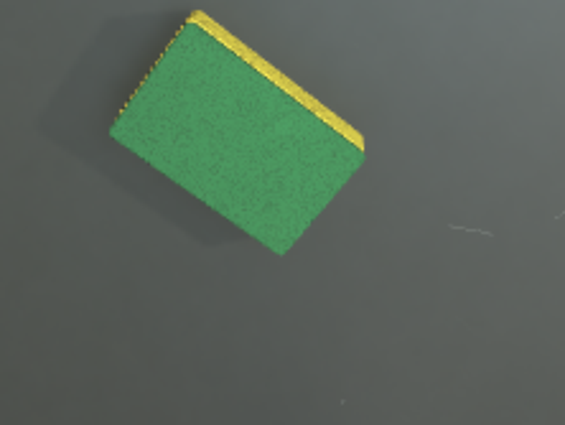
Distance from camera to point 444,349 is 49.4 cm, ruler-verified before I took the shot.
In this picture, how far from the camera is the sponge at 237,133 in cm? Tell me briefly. 42.3 cm.
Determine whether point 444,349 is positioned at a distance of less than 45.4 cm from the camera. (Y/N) N
